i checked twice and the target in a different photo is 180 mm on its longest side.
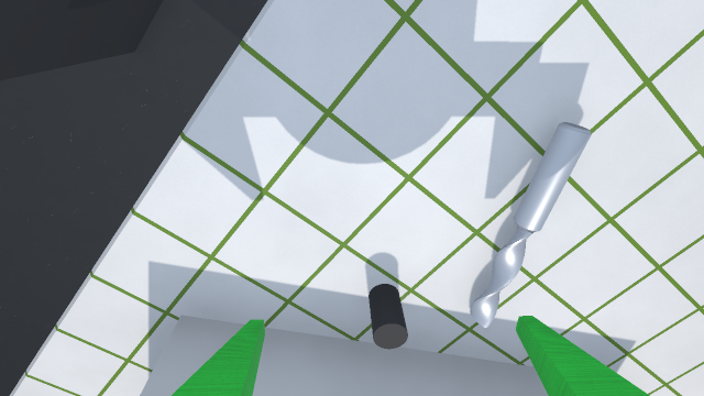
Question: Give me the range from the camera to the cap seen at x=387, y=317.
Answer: 173 mm

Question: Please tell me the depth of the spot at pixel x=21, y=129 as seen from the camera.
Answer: 1001 mm

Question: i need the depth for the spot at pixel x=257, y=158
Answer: 160 mm

